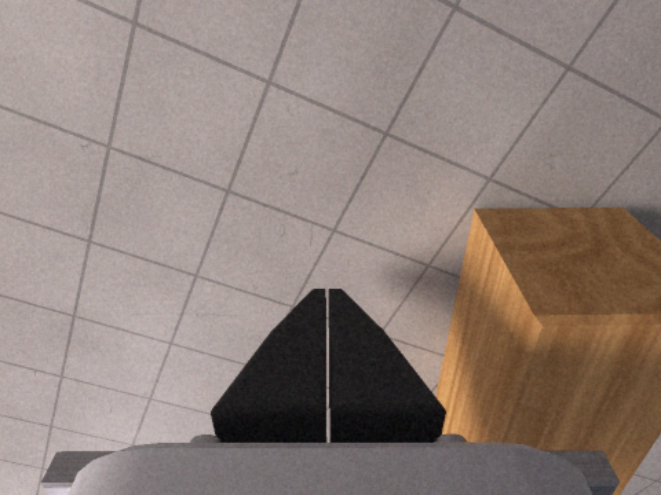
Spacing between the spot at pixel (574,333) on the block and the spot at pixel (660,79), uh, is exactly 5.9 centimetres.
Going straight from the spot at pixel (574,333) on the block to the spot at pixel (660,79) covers 5.9 centimetres.
